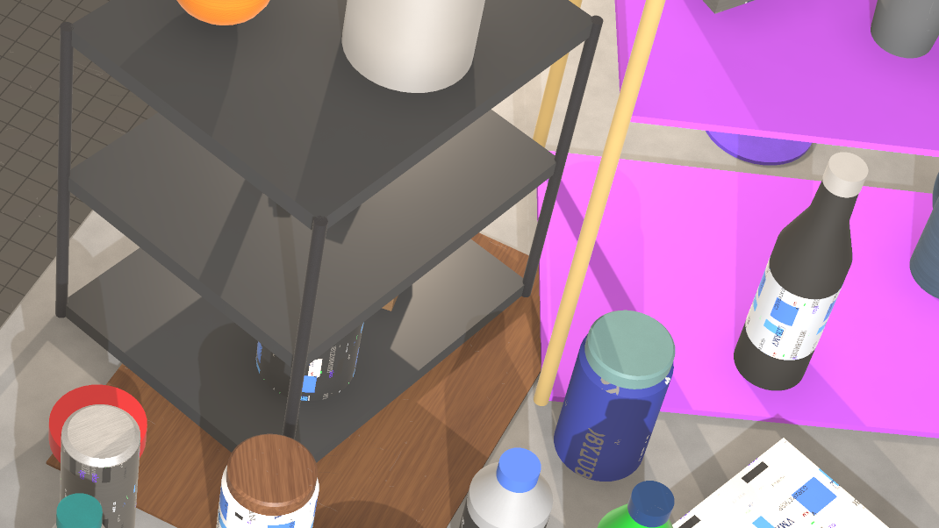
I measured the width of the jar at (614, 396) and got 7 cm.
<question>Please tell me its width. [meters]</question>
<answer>0.07 m</answer>
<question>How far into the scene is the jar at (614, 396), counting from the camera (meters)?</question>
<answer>1.67 m</answer>
